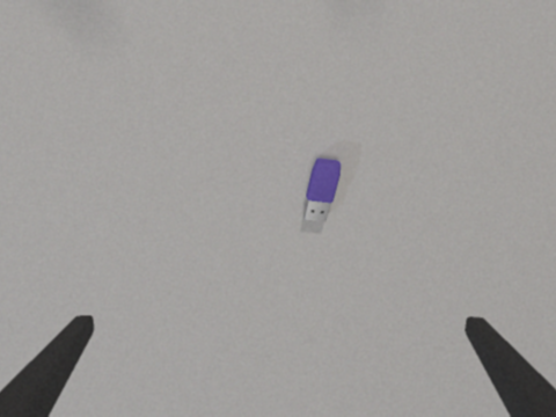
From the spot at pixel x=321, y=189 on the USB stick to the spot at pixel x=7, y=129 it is 15.3 centimetres.
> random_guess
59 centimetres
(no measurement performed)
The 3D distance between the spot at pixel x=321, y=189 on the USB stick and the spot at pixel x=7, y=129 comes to 15.3 centimetres.
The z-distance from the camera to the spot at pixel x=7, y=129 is 25.2 centimetres.
